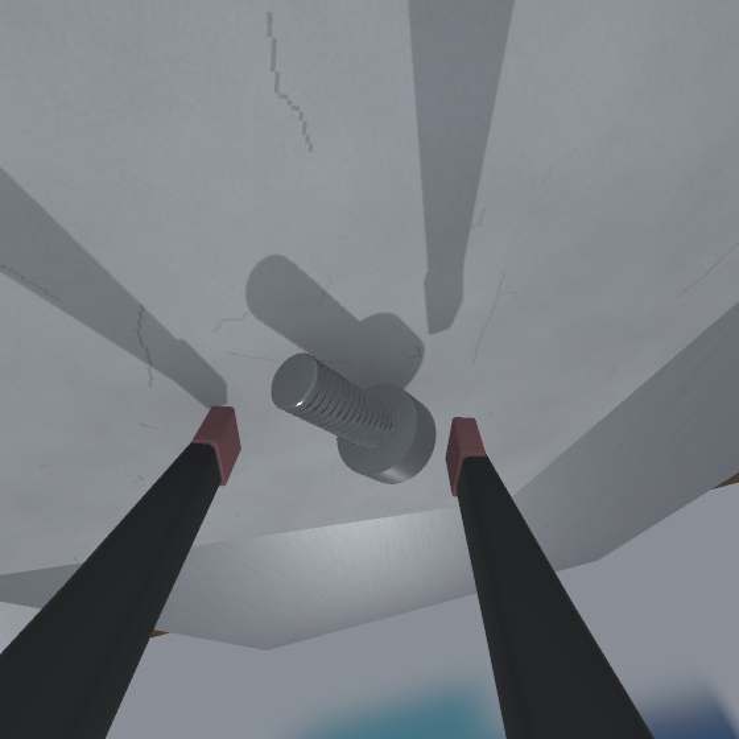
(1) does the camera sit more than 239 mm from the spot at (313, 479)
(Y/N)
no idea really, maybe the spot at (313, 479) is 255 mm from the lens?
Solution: N
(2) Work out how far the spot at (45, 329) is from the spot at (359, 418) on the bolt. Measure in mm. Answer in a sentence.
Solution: From the spot at (359, 418) on the bolt to the spot at (45, 329) it is 77 mm.
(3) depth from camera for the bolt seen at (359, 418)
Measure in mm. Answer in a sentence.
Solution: The camera is separated from the bolt seen at (359, 418) by 112 mm.
